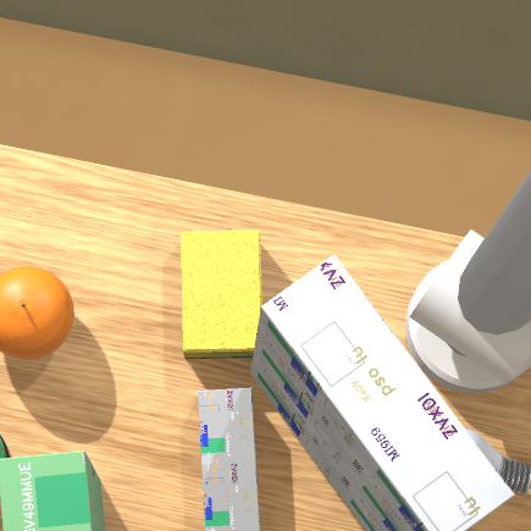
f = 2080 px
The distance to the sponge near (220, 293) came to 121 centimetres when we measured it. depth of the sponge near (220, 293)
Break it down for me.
Depth ≈ 121.0 cm (your figure)
So the depth is 121.0 cm.
